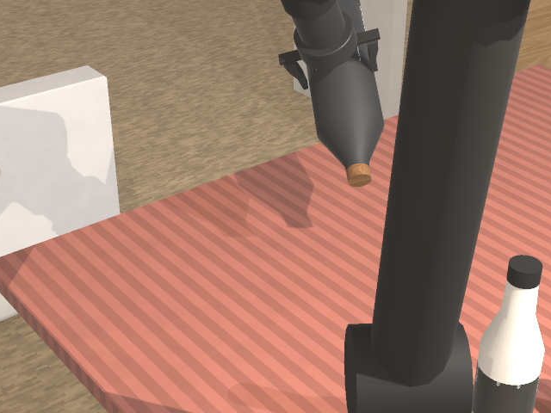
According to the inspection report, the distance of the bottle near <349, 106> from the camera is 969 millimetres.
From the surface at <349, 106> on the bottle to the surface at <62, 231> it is 1051 millimetres.
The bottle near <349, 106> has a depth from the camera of 969 millimetres.
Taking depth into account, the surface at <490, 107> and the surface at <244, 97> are 2382 millimetres apart.
